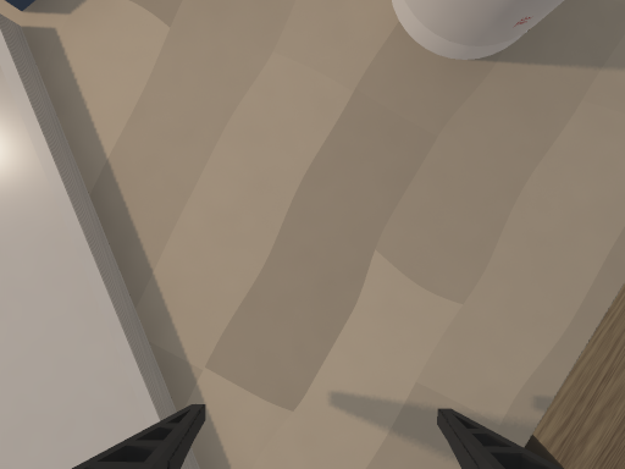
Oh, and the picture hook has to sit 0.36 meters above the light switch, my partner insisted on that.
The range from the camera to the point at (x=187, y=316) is 0.19 meters.
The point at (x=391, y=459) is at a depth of 0.19 meters.
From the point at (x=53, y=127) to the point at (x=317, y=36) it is 0.13 meters.
